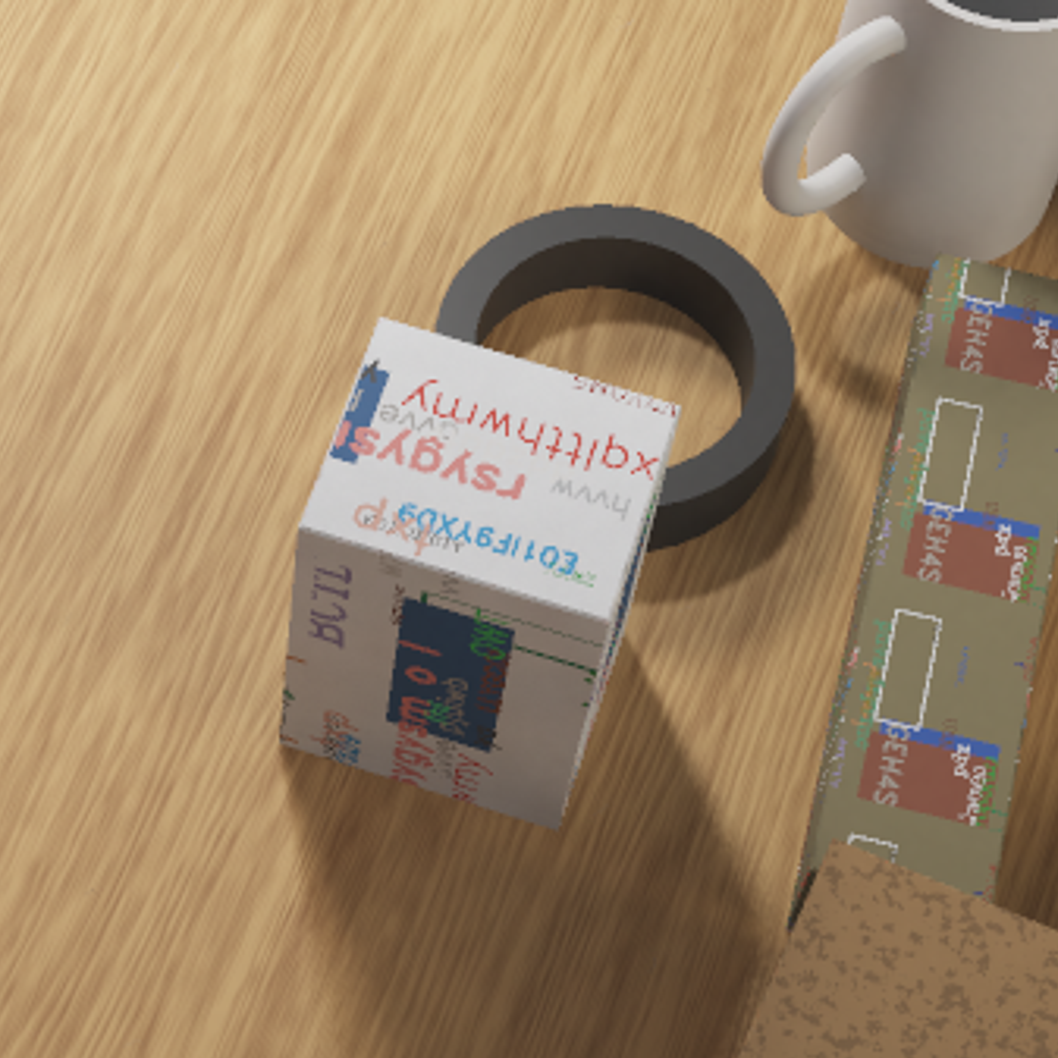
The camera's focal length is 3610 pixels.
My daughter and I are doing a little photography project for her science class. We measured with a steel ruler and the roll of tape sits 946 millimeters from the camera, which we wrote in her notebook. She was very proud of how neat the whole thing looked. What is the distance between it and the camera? 946 millimeters
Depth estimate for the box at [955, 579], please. 879 millimeters
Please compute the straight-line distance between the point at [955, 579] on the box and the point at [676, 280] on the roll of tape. 121 millimeters
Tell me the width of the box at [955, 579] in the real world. 44 millimeters
